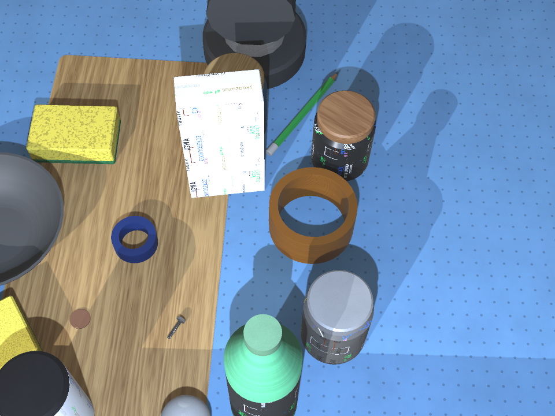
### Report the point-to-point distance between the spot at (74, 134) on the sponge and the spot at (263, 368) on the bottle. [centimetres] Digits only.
41.2

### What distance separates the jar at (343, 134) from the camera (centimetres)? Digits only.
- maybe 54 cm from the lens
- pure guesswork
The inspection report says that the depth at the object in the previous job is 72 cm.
84.7

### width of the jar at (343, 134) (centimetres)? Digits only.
6.5

